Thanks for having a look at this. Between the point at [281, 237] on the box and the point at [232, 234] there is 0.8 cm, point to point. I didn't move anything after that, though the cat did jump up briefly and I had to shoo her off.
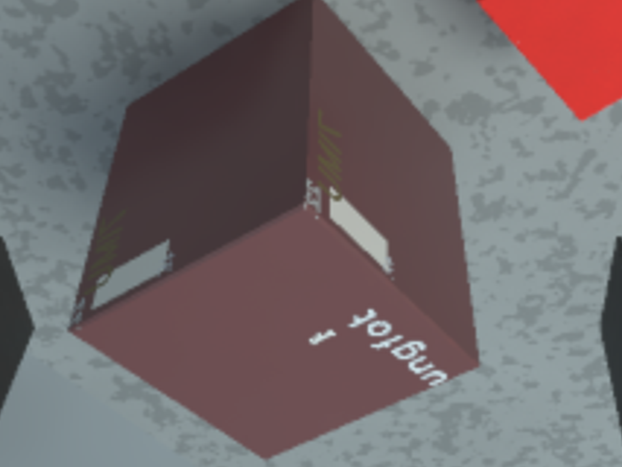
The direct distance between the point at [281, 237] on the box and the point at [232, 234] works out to 0.8 cm.
